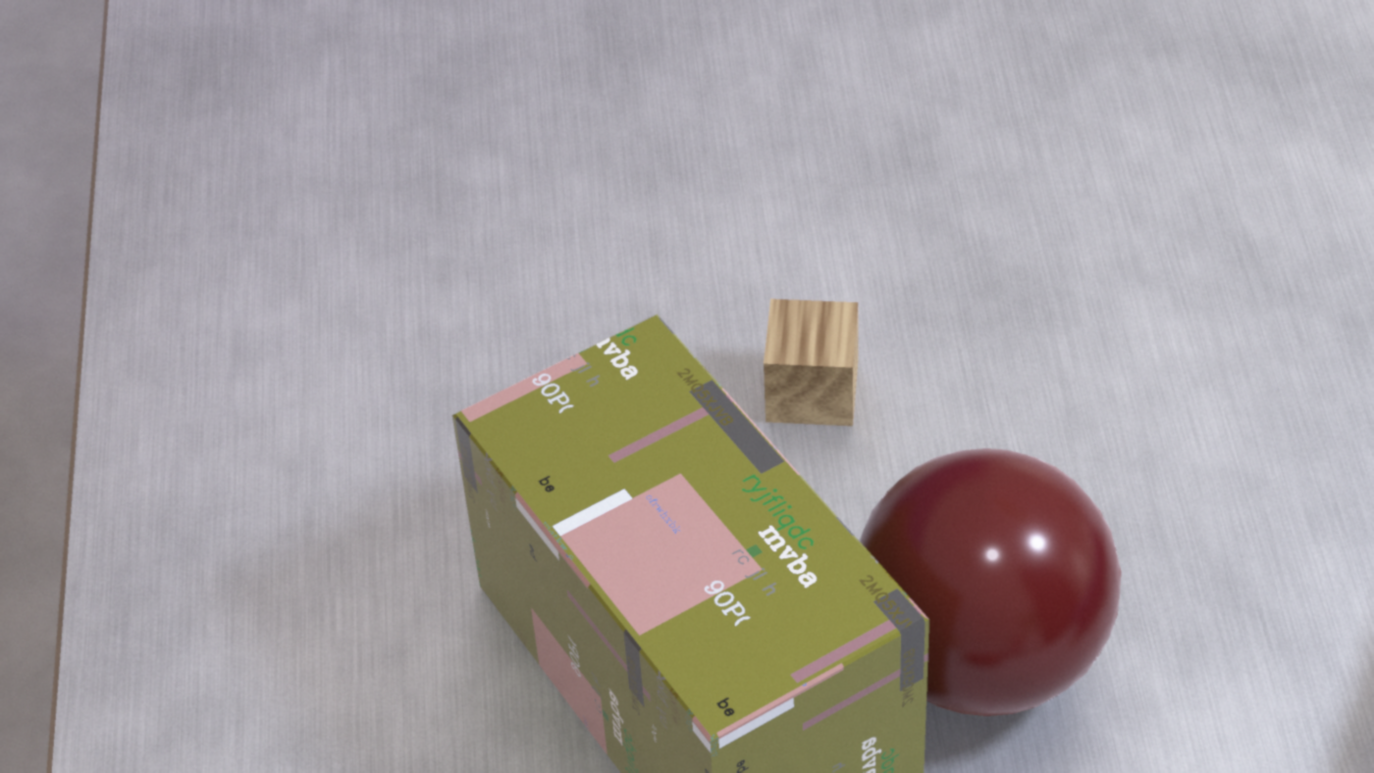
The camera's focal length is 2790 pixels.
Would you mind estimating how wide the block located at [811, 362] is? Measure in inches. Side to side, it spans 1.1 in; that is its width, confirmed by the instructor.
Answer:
1.1 in.
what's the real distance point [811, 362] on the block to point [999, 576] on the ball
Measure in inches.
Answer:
Around 5.1 in.
